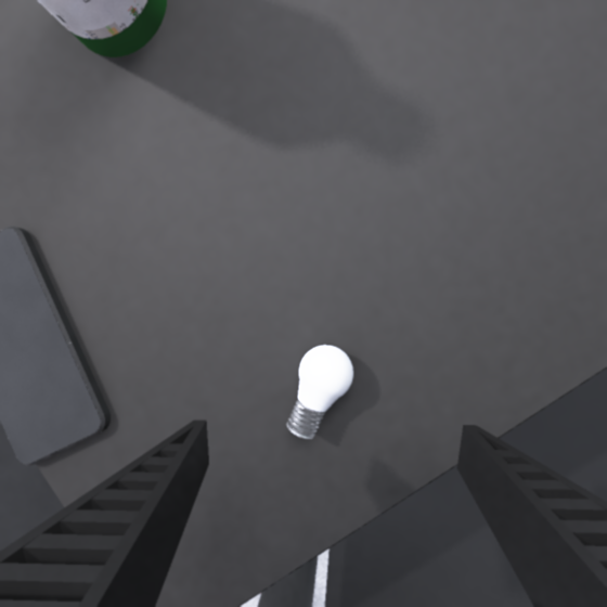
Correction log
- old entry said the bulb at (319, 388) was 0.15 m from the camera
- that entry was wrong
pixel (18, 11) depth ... 0.215 m
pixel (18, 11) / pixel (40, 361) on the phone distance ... 0.23 m
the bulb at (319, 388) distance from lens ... 0.165 m
